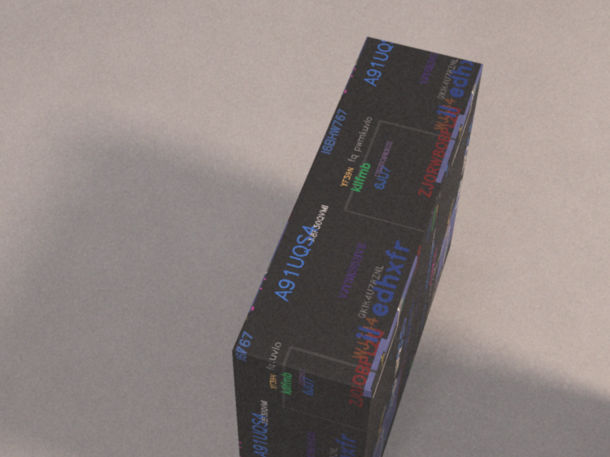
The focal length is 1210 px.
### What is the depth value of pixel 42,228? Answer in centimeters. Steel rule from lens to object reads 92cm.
92cm.

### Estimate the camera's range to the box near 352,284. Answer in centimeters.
Approximately 65.5cm.

